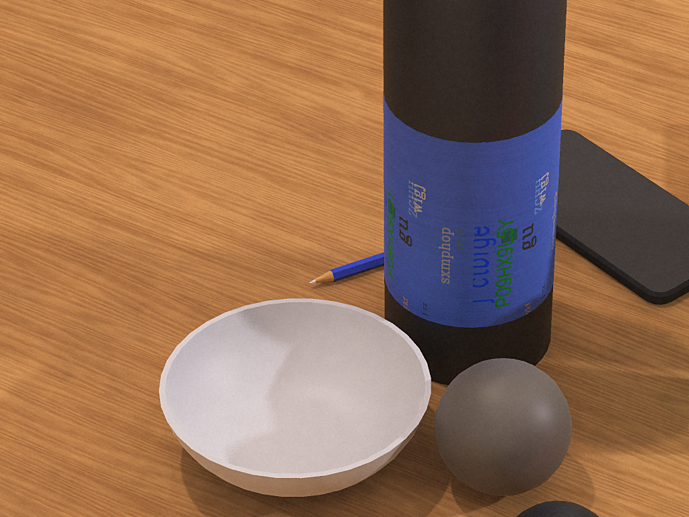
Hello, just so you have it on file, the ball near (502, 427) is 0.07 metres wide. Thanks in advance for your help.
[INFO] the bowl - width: 0.14 metres
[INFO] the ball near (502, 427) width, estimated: 0.07 metres
